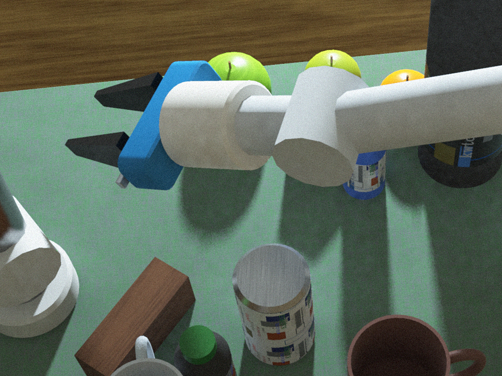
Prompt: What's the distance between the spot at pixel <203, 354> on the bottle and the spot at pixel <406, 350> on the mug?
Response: approx. 19.2 cm

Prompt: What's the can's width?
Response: approx. 6.4 cm

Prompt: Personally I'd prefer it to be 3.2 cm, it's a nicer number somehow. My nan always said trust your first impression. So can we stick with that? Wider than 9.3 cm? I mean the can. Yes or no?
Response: no

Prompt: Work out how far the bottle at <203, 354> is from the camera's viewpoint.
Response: approx. 84.1 cm

